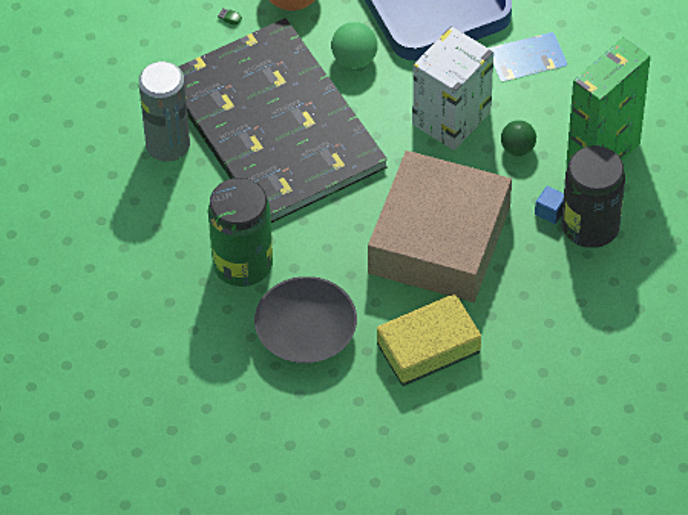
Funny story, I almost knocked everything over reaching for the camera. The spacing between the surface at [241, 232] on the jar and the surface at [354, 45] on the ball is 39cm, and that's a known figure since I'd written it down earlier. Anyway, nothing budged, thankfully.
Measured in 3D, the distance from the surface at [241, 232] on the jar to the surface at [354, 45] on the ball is 39cm.
